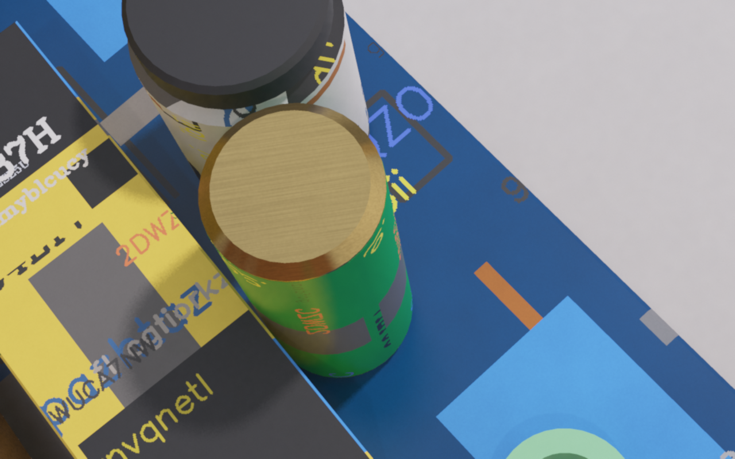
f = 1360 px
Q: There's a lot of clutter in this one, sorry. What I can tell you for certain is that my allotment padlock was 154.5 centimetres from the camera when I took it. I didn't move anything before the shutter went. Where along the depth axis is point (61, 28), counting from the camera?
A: 54.9 centimetres.
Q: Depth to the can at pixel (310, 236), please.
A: 37 centimetres.
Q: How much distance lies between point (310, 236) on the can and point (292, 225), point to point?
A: 0.6 centimetres.
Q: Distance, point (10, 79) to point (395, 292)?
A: 14.9 centimetres.
